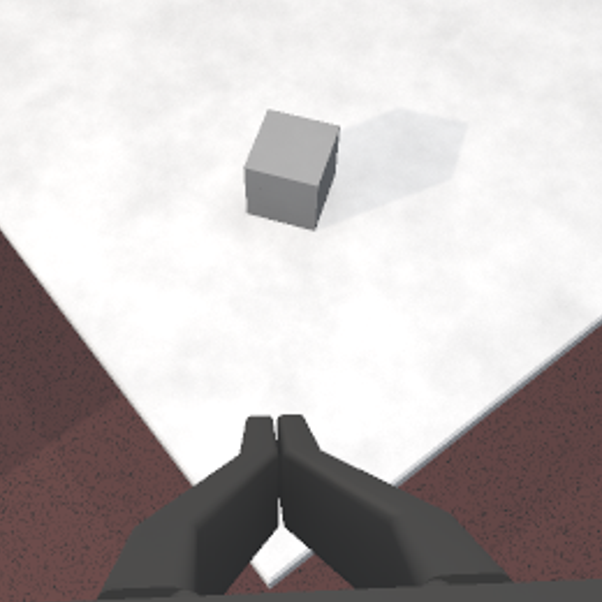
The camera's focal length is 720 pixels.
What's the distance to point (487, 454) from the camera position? About 116.1 cm.
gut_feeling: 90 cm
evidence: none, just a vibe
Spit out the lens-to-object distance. About 116.1 cm.
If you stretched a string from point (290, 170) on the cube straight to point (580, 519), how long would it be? About 90.8 cm.
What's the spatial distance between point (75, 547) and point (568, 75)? About 93.2 cm.
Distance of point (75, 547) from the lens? About 107 cm.
